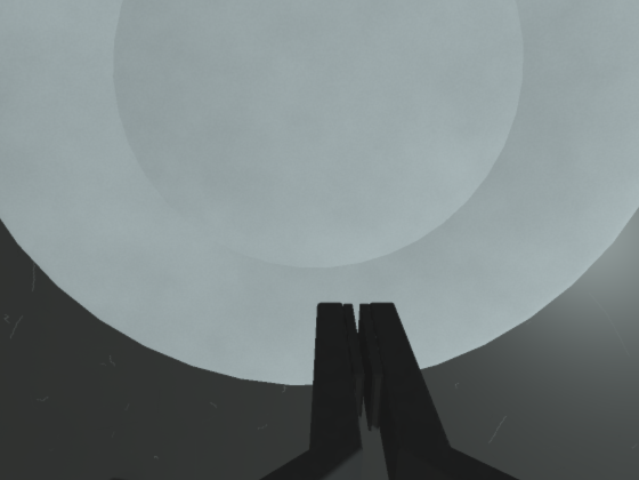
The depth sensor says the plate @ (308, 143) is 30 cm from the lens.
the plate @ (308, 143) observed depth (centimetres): 30
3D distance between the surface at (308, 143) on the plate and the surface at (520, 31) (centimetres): 11.1
